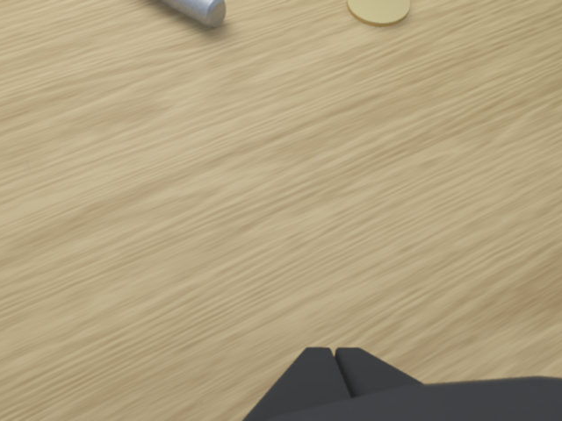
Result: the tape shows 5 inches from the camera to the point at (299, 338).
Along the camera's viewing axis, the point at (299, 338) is 5 inches out.
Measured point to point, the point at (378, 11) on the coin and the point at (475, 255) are 4 inches apart.
